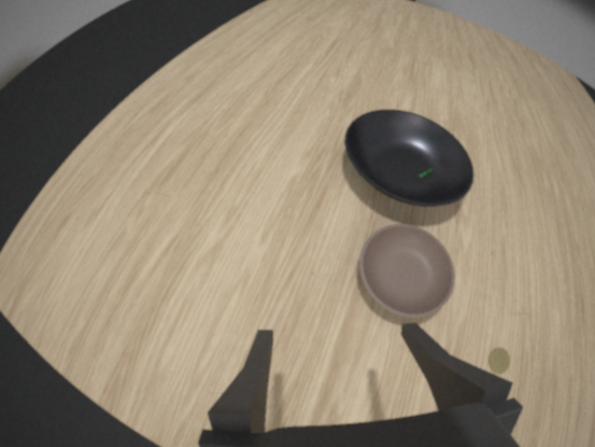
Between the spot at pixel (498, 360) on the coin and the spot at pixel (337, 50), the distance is 53.1 cm.
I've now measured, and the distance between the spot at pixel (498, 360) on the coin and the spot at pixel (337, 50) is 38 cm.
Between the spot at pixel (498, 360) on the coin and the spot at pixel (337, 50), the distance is 38 cm.
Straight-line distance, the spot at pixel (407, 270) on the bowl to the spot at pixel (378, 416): 9 cm.
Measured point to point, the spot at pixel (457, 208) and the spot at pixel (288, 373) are 17.1 cm apart.
